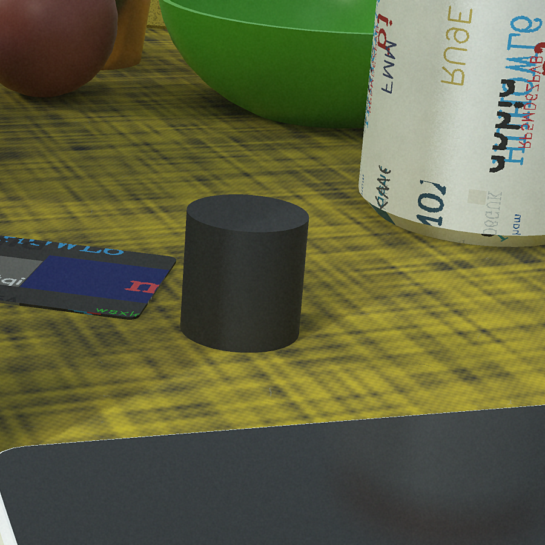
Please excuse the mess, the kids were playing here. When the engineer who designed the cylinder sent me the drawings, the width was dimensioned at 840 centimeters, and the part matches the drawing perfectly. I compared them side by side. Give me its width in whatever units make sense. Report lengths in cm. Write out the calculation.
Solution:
840 centimeters can't be right, so I'll go by the picture.
Distance from the camera: about 39.0 cm
Edge pixels: (183, 269), (303, 277)
Span in pixels = sqrt((303 - 183)^2 + (277 - 269)^2) = 120 px
Focal length: about 1450 px
Physical span = distance from the camera * span in pixels / focal length = 39.0 * 120 / 1450 = 3.2 cm
